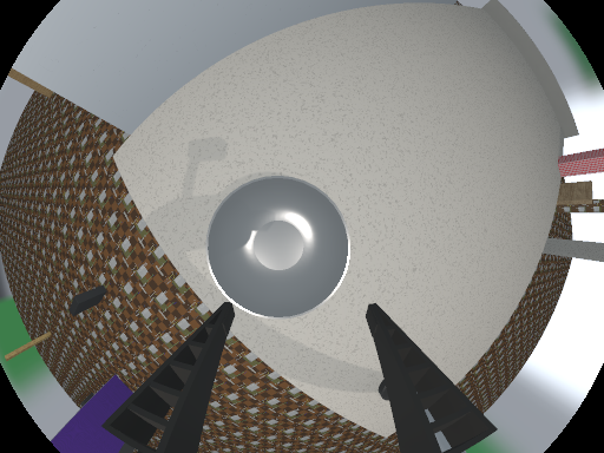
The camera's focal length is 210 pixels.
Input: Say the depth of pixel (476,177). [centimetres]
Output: The camera is 33.1 centimetres from pixel (476,177).
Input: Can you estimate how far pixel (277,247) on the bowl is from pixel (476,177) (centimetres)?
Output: About 44.2 centimetres.
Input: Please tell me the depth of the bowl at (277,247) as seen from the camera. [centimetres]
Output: Roughly 29.6 centimetres from the viewpoint.
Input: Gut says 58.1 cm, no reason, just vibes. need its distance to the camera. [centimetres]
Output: Around 29.6 centimetres.
